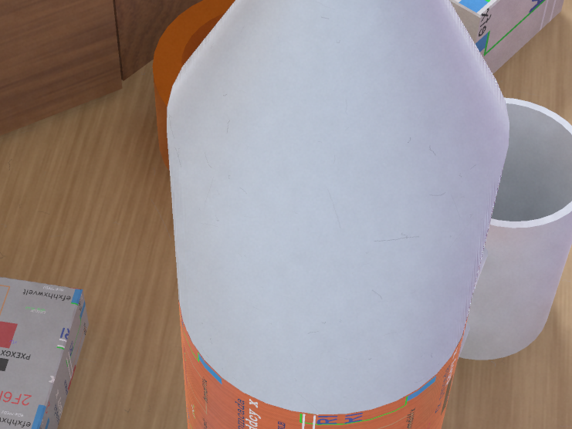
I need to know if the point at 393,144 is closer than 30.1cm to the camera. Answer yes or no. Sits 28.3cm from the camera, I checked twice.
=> Yes.
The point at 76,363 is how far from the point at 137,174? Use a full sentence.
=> The vector from the point at 137,174 to the point at 76,363 has a length of 9.8cm.
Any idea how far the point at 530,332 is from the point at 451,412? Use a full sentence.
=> Taking depth into account, the point at 530,332 and the point at 451,412 are 4.5cm apart.
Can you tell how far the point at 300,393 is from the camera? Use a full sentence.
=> Seen from the camera, the point at 300,393 lies at a depth of 34cm.
